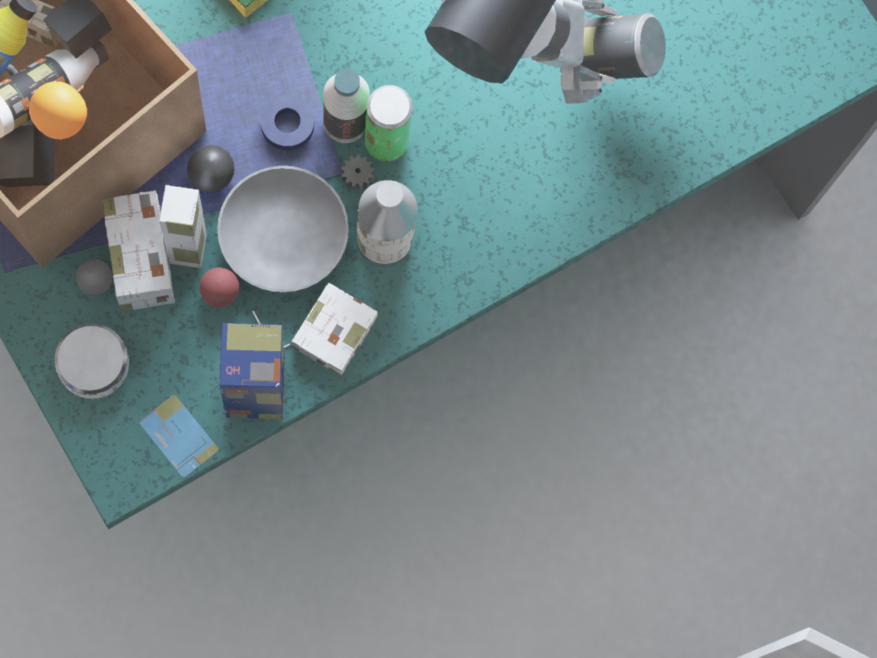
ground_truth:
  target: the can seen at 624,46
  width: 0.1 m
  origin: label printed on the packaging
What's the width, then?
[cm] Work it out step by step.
Actual size: about 10.0 cm (as stated)
There's nothing to calculate: the width is 10.0 cm.
